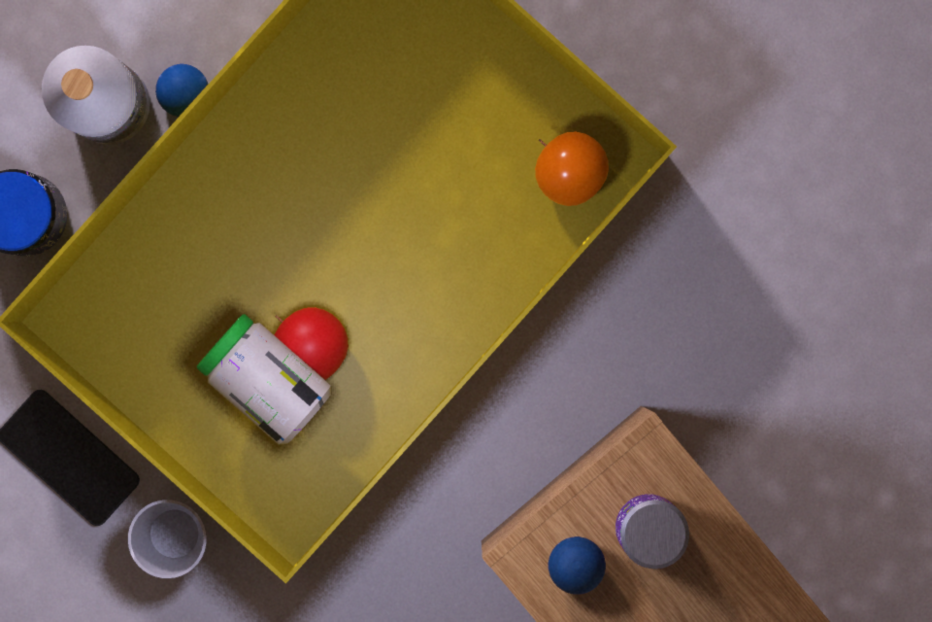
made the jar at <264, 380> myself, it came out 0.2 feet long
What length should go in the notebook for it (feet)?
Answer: 0.2 feet.
